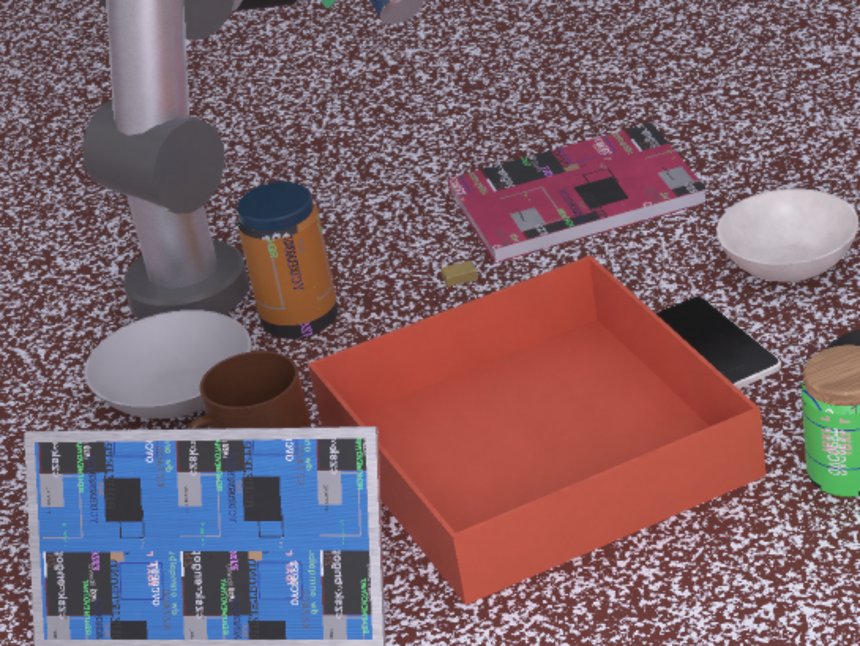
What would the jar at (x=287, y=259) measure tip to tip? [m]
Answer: About 0.15 m
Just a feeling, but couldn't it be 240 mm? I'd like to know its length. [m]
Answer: About 0.15 m
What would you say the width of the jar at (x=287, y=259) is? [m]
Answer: About 0.08 m
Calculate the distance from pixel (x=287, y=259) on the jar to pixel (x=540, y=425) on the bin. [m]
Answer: About 0.32 m
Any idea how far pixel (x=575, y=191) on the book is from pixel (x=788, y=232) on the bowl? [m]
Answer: About 0.24 m
